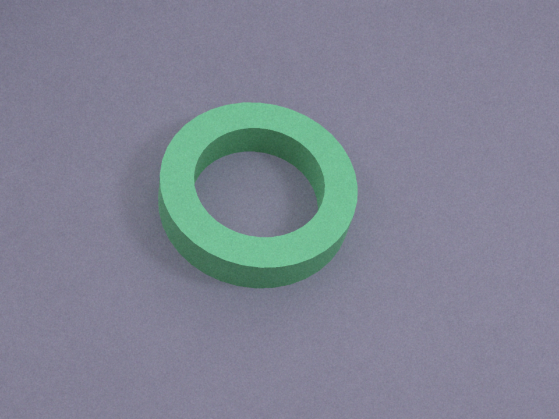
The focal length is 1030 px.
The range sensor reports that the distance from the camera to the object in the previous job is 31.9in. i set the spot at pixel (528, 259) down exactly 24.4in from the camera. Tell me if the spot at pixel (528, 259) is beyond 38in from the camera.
no

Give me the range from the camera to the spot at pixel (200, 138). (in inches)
23.8in

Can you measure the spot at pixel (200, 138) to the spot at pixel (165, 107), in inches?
2in

